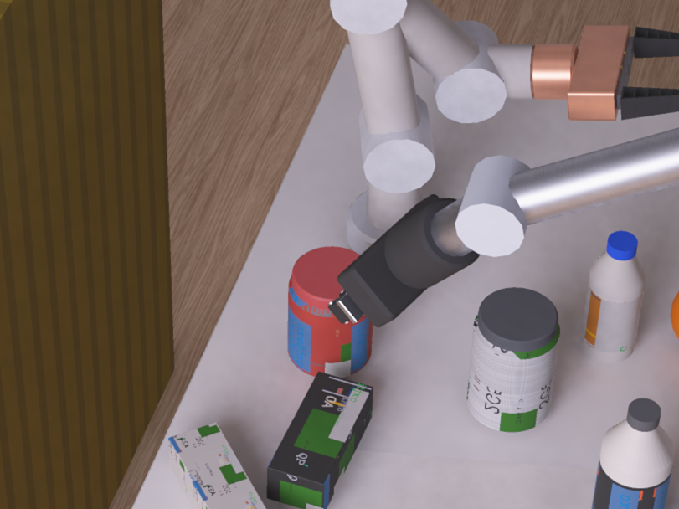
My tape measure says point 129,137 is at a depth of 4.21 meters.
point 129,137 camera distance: 4.21 meters
